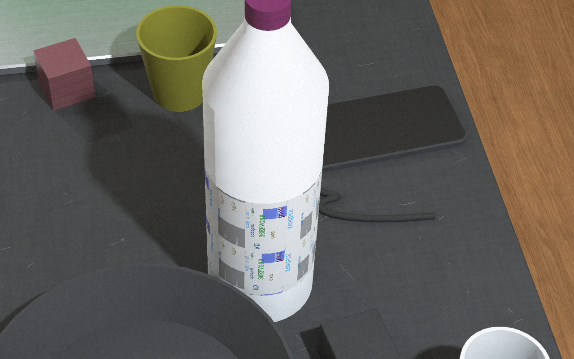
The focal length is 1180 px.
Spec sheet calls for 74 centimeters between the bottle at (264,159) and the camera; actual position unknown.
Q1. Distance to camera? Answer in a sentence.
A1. It's roughly 81 centimeters from the lens.

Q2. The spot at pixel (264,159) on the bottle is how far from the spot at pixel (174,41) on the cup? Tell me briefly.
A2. Estimated: 34 centimeters.

